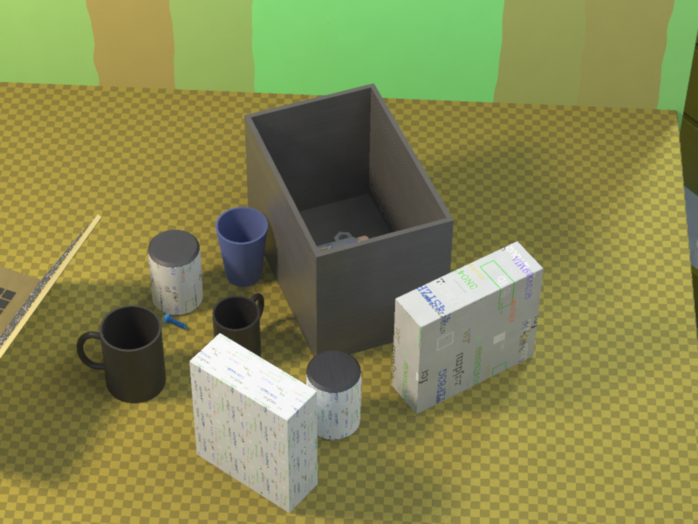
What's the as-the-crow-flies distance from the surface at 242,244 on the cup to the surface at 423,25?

around 1.7 ft

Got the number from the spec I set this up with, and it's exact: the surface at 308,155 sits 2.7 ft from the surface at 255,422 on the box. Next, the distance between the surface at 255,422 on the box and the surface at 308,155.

2.7 ft

